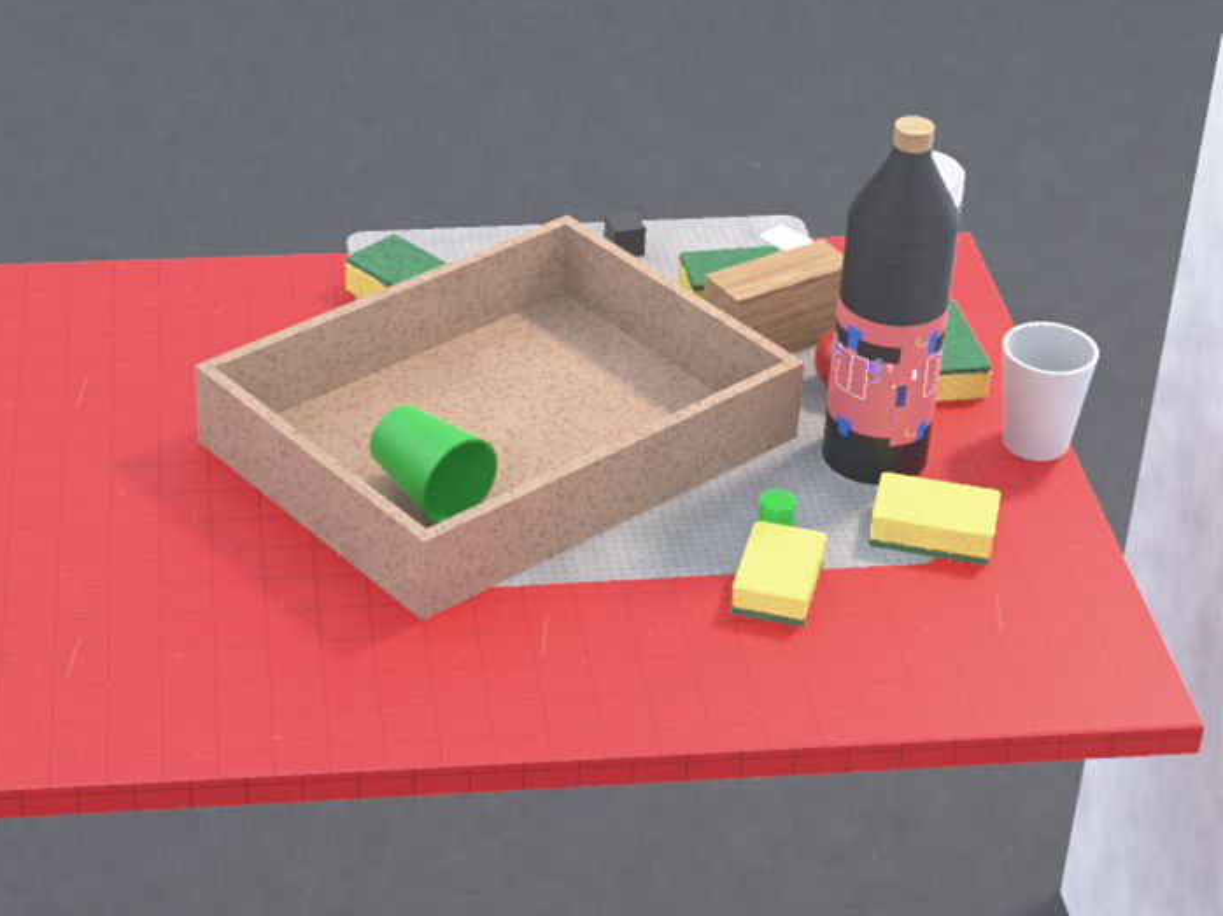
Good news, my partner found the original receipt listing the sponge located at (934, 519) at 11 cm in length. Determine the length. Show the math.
Physical size = 11.0 cm, as given
There's nothing to calculate: the length is 11.0 cm.
